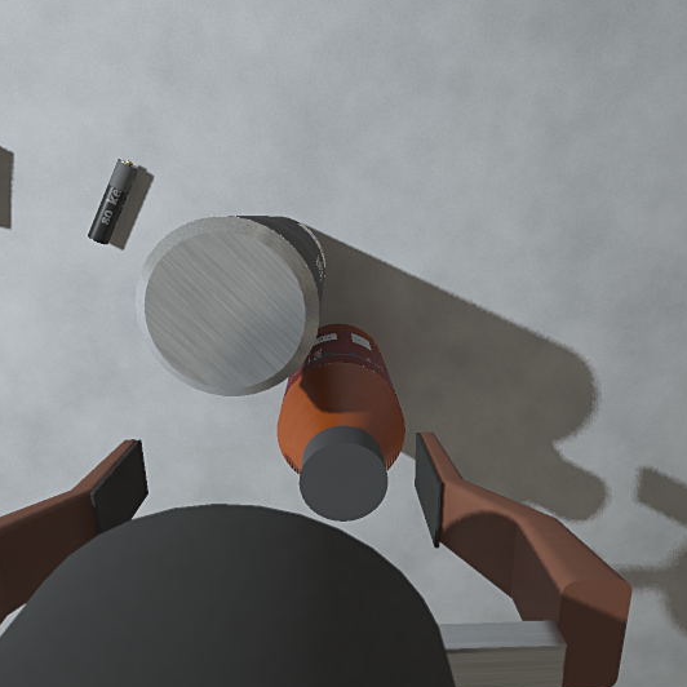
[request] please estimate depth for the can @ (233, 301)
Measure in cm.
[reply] The z-distance from the camera to the can @ (233, 301) is 12.9 centimeters.
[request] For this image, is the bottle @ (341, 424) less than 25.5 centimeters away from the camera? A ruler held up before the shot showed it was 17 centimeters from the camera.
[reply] yes
